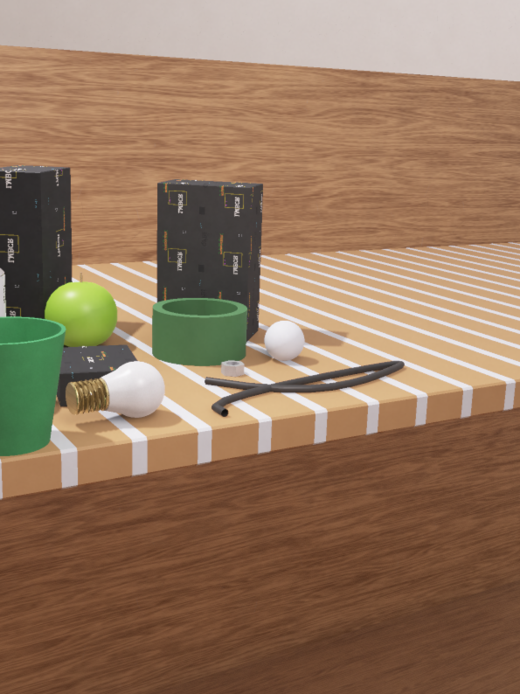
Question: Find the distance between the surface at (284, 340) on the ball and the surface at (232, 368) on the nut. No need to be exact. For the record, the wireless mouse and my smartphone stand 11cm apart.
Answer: 7cm

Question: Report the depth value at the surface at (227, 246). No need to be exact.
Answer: 95cm

